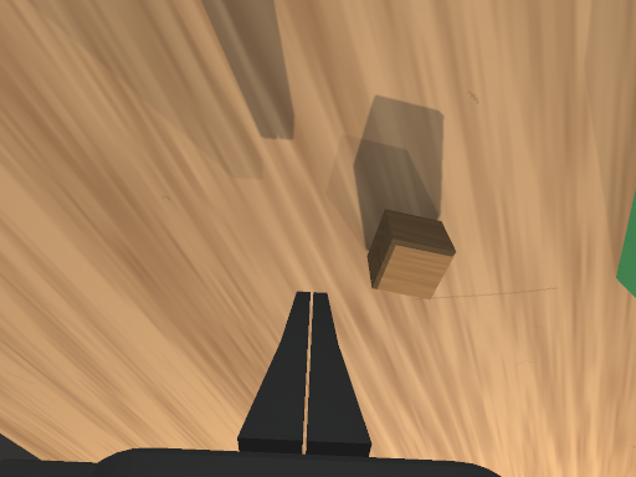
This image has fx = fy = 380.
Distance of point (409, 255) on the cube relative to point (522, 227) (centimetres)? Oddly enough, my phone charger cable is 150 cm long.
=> 5 centimeters
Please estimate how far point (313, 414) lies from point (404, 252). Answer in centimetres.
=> 6.1 centimeters
